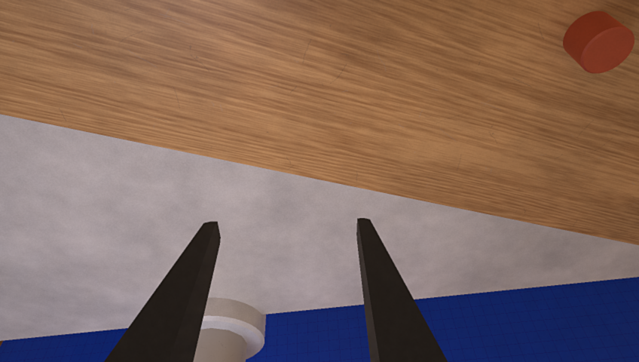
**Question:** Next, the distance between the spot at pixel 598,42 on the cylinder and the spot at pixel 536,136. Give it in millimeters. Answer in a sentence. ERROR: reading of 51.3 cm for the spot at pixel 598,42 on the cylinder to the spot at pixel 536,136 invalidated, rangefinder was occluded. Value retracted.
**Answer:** That's roughly 73 millimetres.

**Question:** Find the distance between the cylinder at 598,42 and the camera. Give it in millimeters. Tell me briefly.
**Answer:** 195 millimetres from the camera.

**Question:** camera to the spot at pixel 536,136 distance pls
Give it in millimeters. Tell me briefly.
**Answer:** 258 millimetres.

